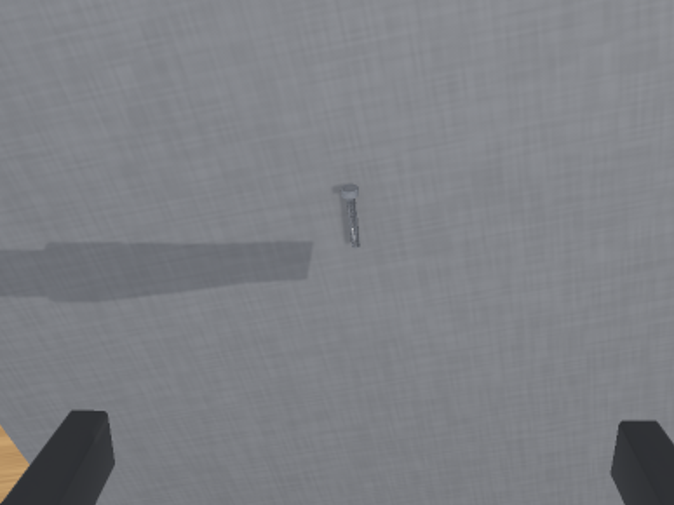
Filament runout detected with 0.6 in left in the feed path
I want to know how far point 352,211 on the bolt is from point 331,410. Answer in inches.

about 3.9 in

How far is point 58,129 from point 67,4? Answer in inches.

about 1.6 in

